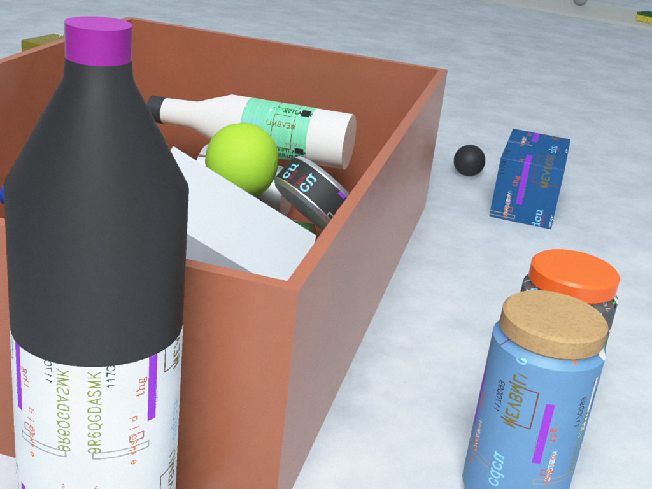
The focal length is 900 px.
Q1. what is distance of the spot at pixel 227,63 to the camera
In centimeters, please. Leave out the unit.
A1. 108.5

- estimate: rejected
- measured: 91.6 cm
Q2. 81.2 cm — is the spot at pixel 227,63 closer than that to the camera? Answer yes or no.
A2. no

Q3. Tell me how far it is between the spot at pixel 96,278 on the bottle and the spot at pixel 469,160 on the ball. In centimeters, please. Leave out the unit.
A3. 71

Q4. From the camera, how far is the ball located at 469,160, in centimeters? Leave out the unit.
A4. 100.4

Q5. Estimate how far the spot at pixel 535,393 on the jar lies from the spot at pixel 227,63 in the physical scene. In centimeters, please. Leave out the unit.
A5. 56.3

